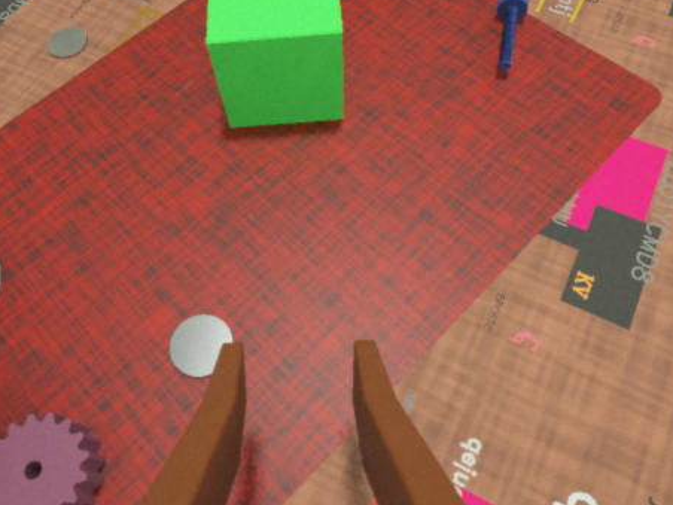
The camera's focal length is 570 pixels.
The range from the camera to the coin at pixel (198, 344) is 0.22m.
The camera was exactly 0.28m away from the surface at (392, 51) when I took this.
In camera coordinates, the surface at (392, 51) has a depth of 0.28m.
